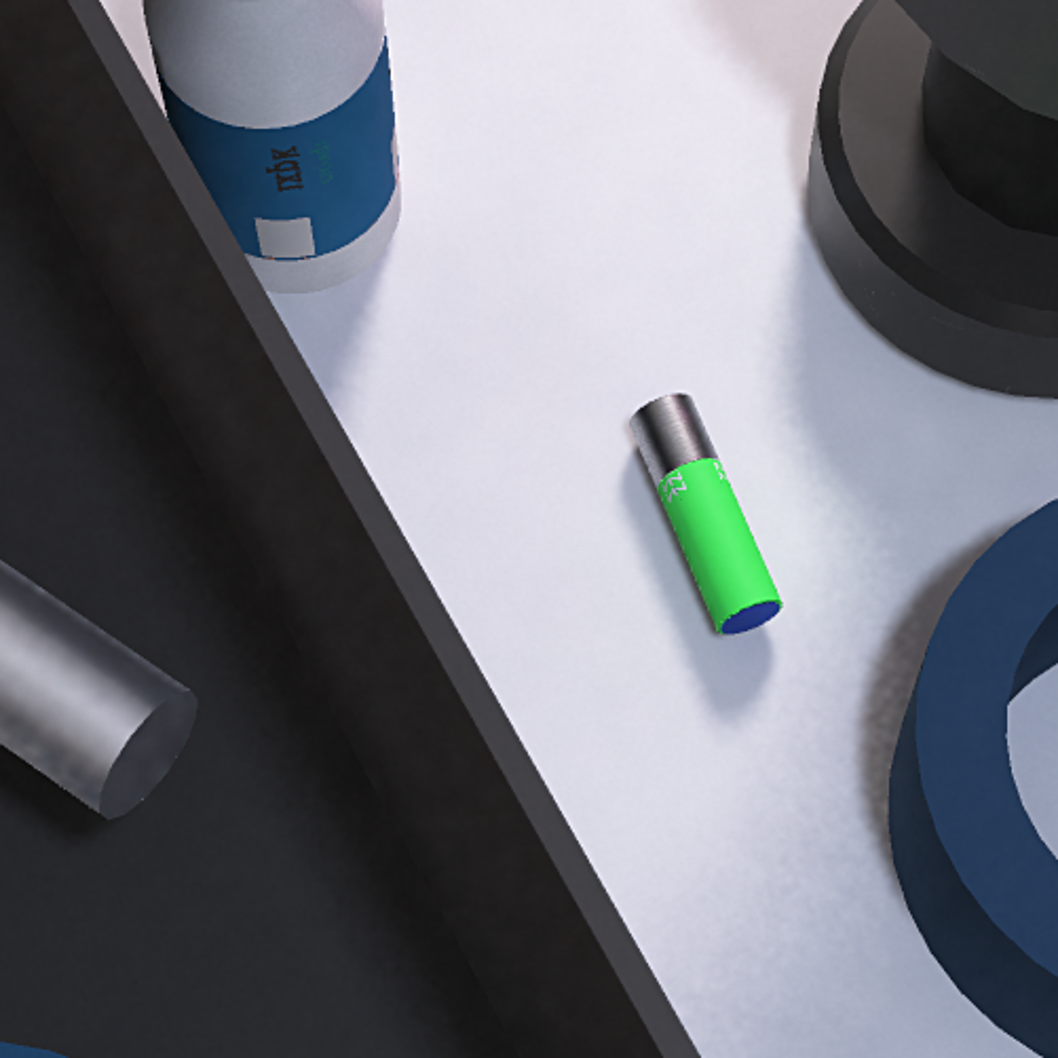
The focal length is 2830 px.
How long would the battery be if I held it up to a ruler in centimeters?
5.2
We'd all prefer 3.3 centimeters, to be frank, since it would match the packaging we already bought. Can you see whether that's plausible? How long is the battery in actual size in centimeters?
5.2
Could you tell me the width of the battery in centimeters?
1.4
